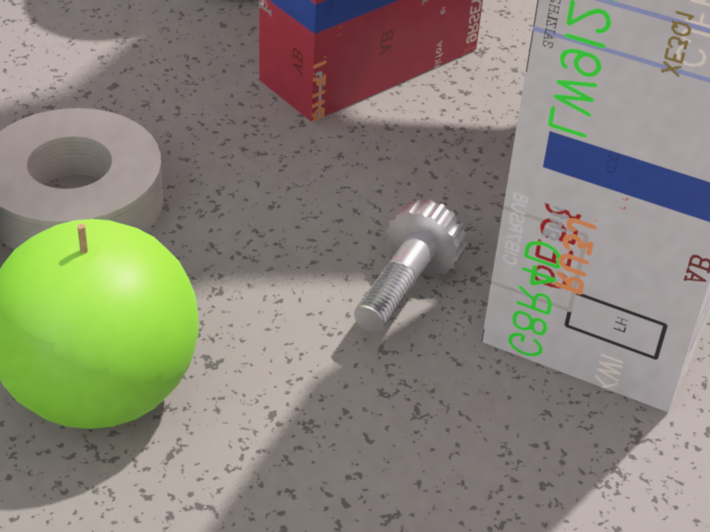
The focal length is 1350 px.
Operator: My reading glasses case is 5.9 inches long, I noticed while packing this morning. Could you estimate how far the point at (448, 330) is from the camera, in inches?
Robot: 18.9 inches
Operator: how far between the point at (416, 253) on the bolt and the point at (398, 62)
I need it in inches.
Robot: 5.1 inches
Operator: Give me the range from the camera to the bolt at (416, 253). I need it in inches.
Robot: 18.9 inches
